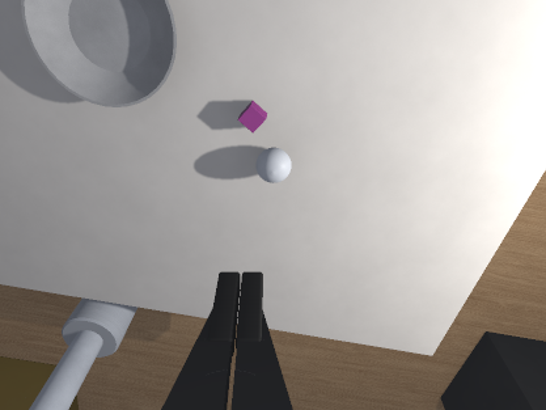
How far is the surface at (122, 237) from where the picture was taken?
47.9 cm
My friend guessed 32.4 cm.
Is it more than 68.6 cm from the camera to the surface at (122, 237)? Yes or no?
no
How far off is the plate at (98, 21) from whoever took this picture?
34 cm
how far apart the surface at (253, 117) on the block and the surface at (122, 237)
25.6 cm
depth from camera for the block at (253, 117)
36.6 cm
